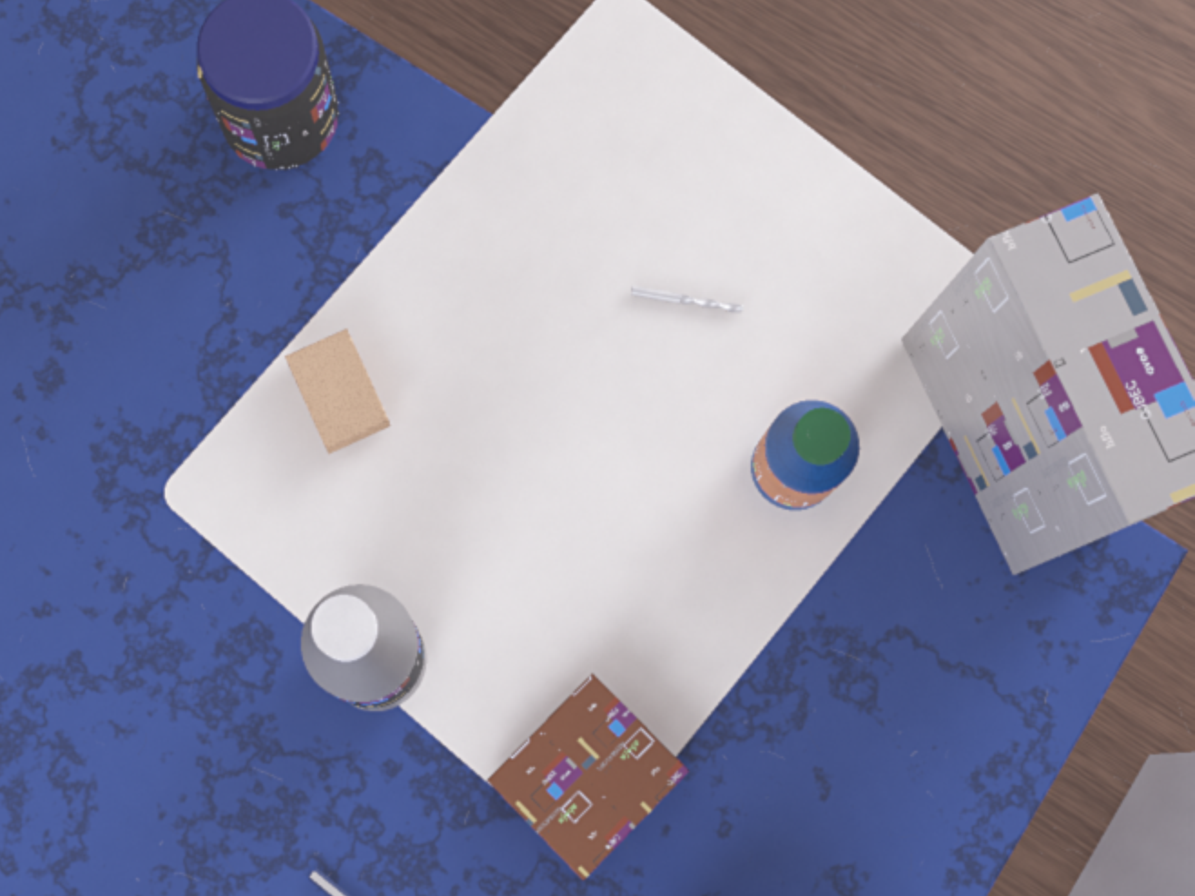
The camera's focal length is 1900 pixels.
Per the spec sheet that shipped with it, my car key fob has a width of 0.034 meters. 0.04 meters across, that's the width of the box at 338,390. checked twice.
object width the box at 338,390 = 0.04 meters
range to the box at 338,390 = 1.137 meters
